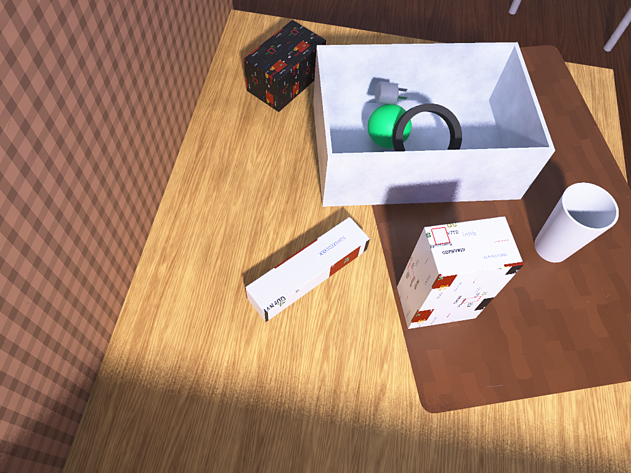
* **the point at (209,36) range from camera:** 0.88 metres
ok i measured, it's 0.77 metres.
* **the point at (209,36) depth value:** 0.77 metres
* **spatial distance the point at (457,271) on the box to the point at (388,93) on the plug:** 0.29 metres
